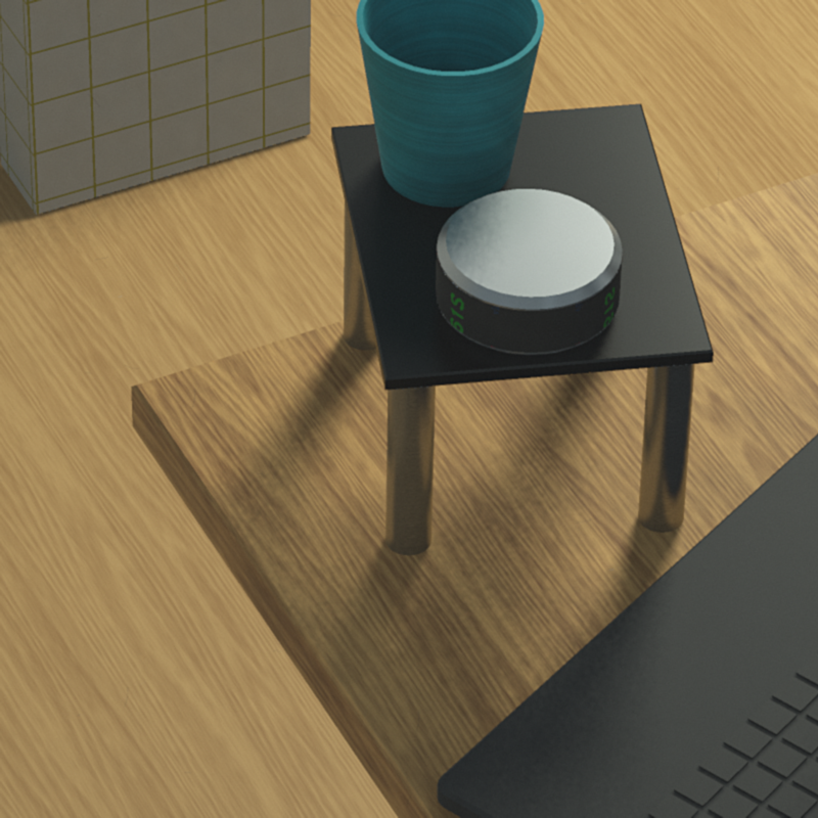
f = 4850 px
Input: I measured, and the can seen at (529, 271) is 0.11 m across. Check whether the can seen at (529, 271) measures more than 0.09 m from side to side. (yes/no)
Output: yes
